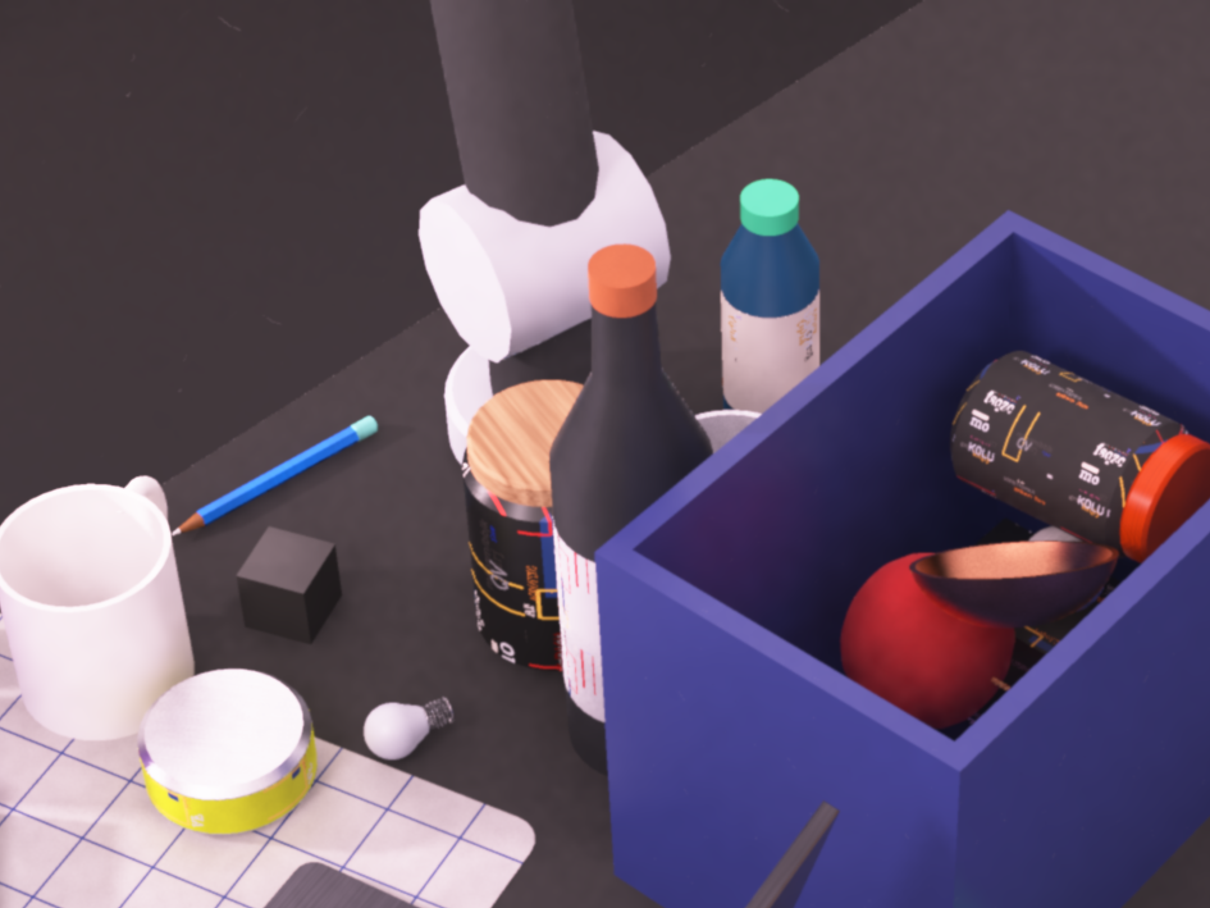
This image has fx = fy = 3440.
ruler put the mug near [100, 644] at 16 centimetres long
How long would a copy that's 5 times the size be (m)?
0.8 m

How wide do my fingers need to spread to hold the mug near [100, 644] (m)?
0.11 m

